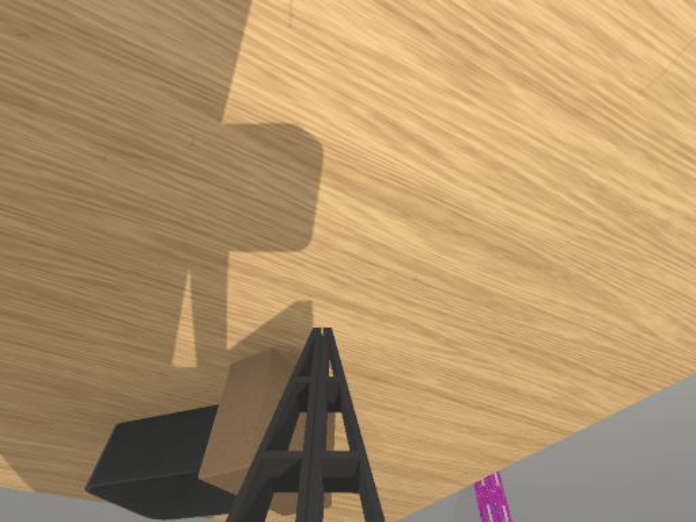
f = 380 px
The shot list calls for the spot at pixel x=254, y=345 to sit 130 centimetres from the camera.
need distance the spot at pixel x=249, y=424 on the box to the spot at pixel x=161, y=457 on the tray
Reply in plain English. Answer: Just about 9.9 centimetres.
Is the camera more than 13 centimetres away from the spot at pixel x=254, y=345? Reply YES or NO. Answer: YES
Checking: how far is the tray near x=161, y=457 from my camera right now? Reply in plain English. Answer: Around 22.7 centimetres.
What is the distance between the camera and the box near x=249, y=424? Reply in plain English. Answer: Close to 17 centimetres.
